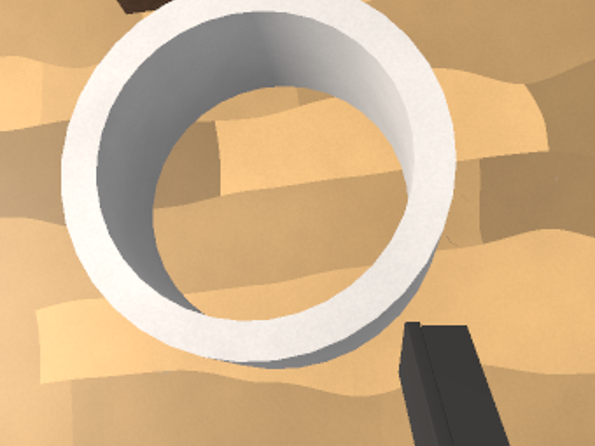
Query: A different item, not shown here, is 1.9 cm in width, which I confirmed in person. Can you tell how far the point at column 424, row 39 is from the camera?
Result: 23.5 cm.
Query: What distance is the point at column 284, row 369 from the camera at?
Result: 21.9 cm.
